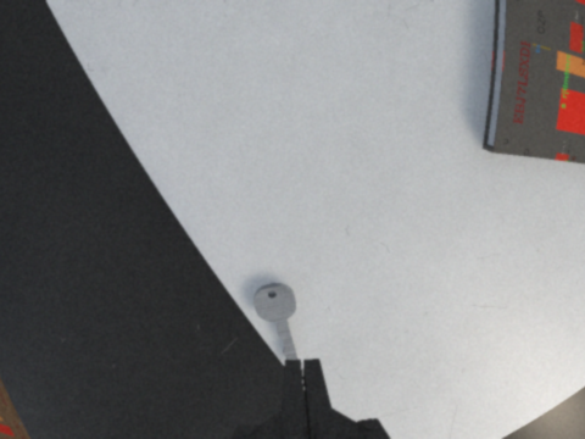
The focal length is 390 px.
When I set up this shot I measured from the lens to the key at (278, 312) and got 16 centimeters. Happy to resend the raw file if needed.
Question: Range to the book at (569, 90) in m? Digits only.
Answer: 0.126

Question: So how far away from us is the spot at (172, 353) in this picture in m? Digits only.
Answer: 0.17

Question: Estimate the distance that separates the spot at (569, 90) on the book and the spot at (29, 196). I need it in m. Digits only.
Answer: 0.231

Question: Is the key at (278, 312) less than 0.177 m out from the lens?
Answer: Yes

